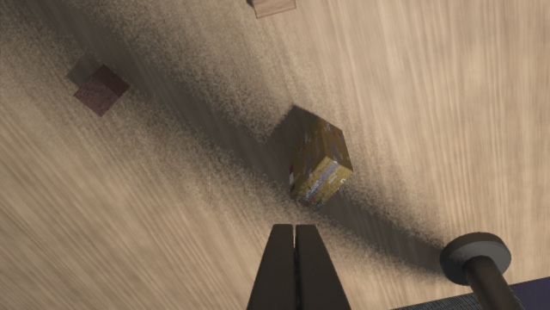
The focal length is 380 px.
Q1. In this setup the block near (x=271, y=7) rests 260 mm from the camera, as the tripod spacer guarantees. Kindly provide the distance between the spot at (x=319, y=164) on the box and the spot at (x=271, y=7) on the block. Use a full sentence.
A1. Measured point to point, the spot at (x=319, y=164) on the box and the spot at (x=271, y=7) on the block are 114 mm apart.

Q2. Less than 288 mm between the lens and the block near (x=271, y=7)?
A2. yes

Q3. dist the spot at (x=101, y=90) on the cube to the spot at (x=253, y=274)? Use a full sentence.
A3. In the real scene, the spot at (x=101, y=90) on the cube and the spot at (x=253, y=274) are separated by 258 mm, point to point.

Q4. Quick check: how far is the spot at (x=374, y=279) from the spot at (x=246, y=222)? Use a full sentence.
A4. The 3D distance between the spot at (x=374, y=279) and the spot at (x=246, y=222) comes to 167 mm.

